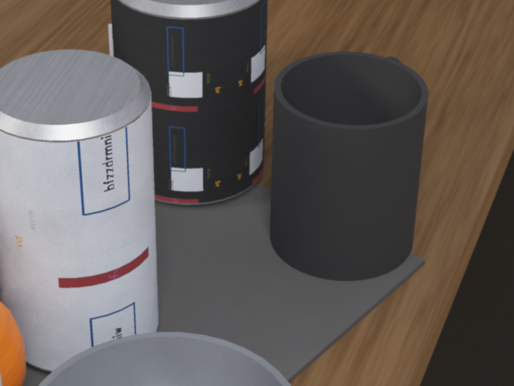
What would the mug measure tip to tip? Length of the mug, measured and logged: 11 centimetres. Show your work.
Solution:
Real size = 11.0 cm (from the question)
No estimate is needed, so the answer is 11.0 cm.
